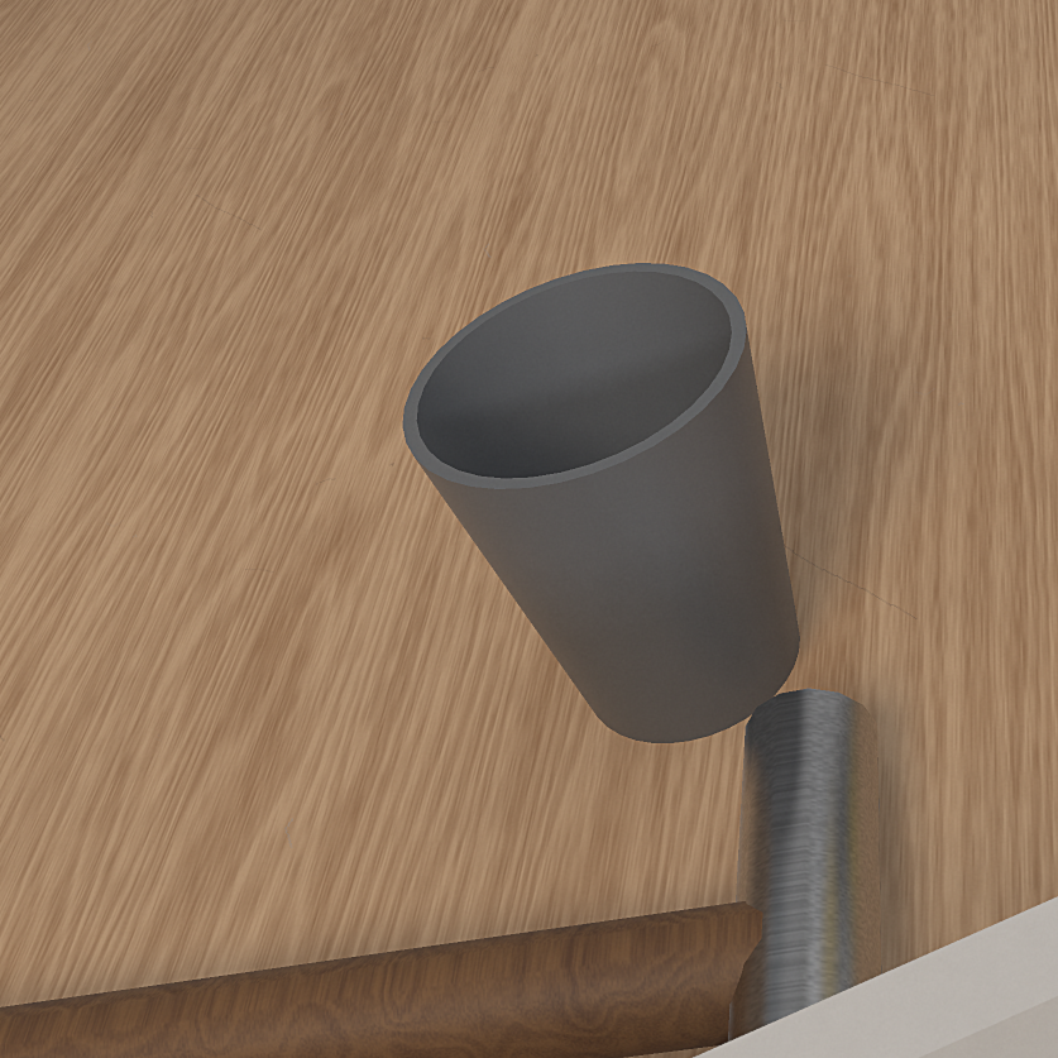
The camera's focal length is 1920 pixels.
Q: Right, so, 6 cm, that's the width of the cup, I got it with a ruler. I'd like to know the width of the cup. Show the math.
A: Physical size: about 6.0 cm (your figure)
No estimate is needed, so the answer is 6.0 cm.
